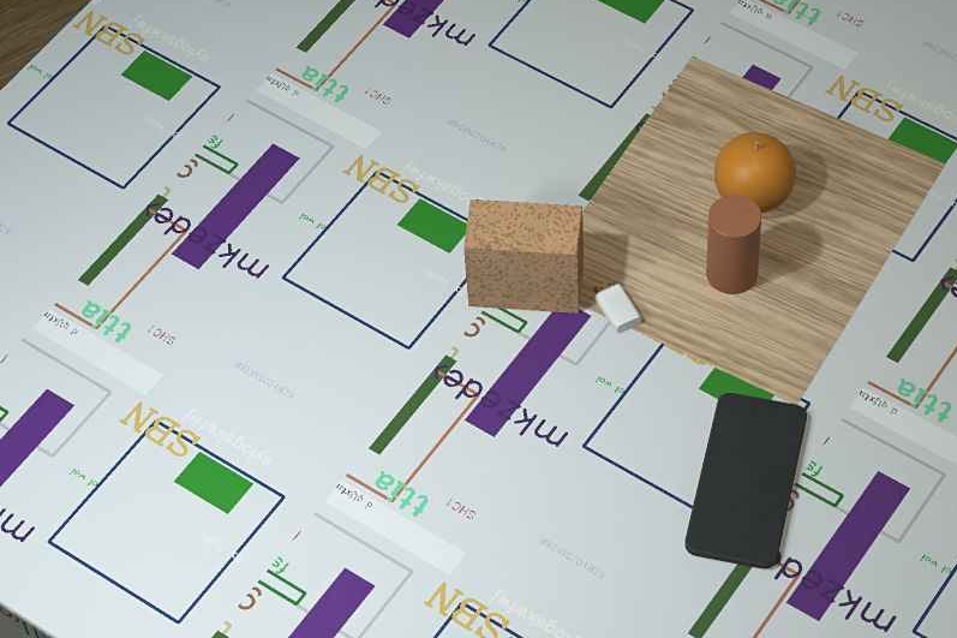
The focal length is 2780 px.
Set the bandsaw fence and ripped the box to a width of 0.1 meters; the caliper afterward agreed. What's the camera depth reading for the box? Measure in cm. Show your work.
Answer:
Actual size ≈ 10.0 cm (given)
Endpoints: (464, 252), (583, 259)
Size in the image = √((583 - 464)² + (259 - 252)²) = 119 px
Depth = focal length · actual size / size in the image = 2780 · 10.0 / 119 = 233.6 cm
